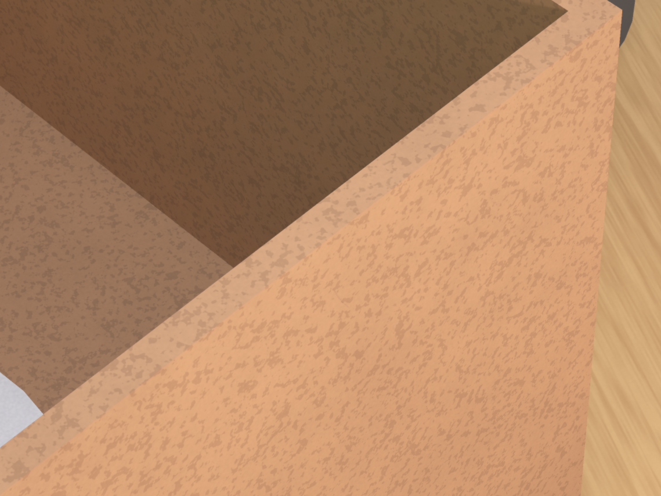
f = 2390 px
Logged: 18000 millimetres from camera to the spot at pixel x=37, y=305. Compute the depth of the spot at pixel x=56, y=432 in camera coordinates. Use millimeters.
392 millimetres
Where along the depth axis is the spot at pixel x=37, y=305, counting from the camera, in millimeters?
That 18000 millimetres doesn't fit this picture. I'd estimate 624 millimetres.
